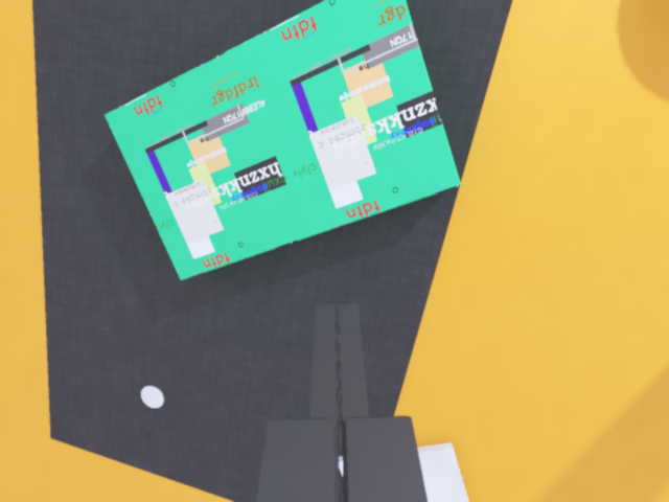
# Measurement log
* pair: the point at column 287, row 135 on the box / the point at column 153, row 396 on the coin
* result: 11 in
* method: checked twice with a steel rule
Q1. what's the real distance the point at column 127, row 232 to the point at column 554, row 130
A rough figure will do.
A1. I get 13 in.

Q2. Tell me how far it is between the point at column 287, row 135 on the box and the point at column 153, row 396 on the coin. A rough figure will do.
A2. That's given as 11 in.

